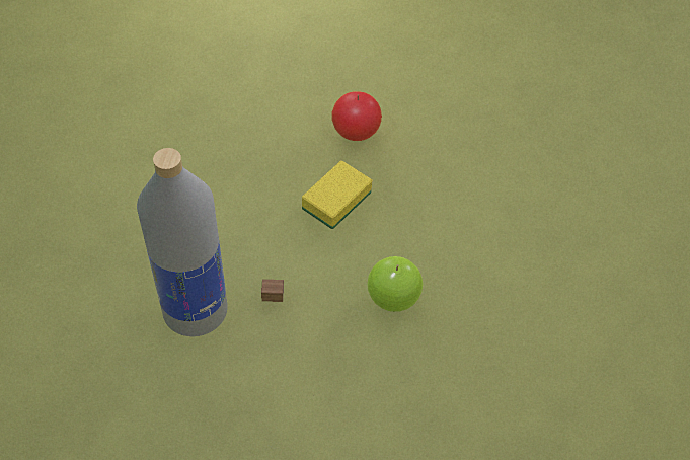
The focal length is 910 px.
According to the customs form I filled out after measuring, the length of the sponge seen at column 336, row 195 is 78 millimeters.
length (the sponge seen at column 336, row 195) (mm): 78
